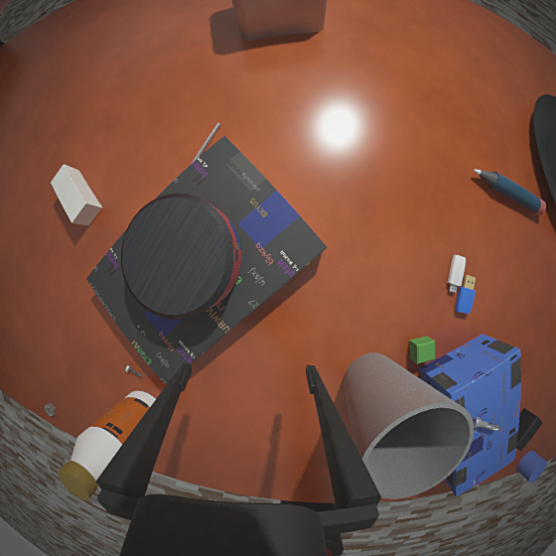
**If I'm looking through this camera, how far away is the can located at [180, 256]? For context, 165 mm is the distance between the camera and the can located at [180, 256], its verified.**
165 mm

